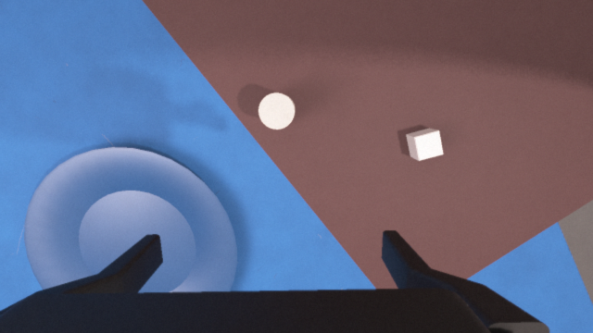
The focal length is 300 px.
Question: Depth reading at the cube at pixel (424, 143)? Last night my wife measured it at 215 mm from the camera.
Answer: 215 mm.

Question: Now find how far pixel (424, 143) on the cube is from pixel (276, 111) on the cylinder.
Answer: 108 mm.

